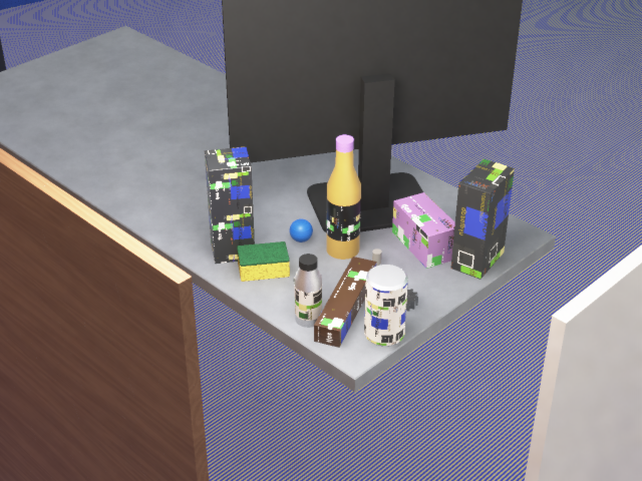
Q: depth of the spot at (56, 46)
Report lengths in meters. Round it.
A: Roughly 4.7 m.
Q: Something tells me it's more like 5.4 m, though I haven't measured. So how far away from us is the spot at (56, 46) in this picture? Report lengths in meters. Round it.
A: Roughly 4.7 m.
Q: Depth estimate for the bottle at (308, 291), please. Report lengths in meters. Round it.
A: Roughly 1.7 m.
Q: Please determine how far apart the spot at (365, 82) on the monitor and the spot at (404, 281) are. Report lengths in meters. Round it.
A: Roughly 0.4 m.
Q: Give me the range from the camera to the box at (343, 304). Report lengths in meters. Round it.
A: Roughly 1.8 m.
